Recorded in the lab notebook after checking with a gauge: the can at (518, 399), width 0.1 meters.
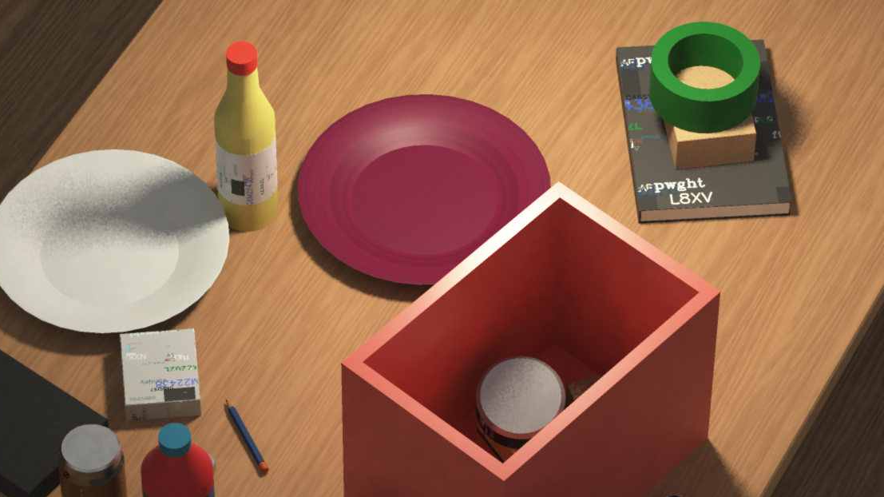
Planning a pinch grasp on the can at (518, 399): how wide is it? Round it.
0.1 meters
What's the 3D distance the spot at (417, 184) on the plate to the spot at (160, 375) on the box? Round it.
0.4 meters
